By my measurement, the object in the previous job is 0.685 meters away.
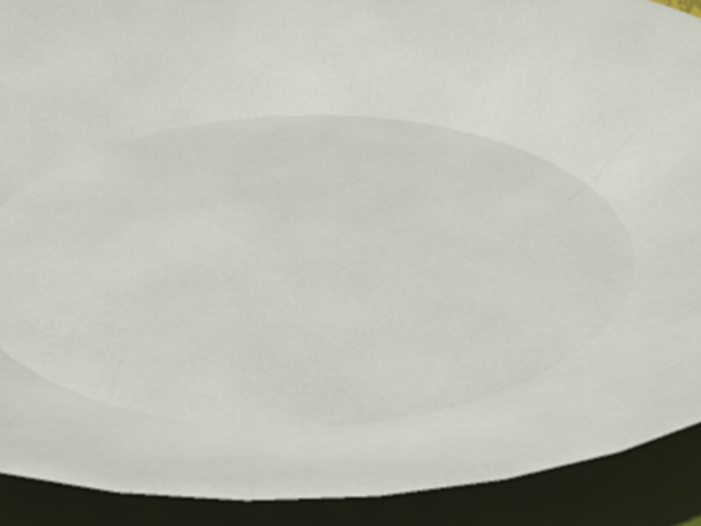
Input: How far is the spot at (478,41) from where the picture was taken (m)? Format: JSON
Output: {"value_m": 0.469}
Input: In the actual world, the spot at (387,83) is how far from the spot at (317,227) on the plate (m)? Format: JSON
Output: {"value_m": 0.053}
